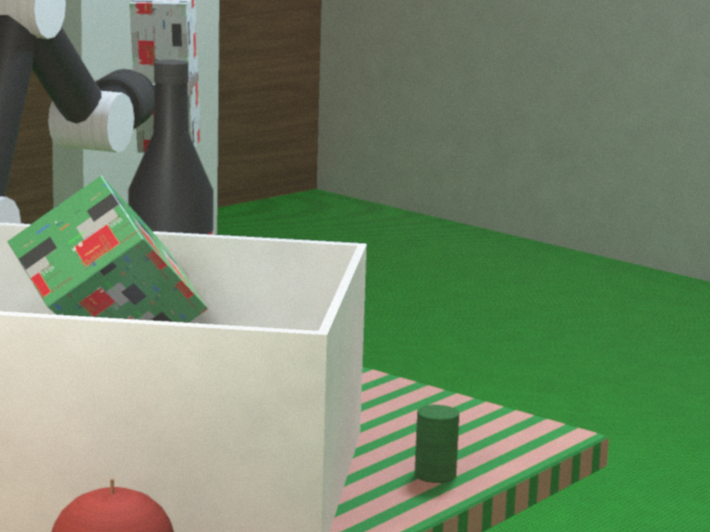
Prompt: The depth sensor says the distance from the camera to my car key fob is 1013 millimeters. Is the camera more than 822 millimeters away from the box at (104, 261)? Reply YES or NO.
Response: YES.

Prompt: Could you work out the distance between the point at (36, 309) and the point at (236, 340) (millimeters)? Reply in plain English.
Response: roughly 341 millimeters

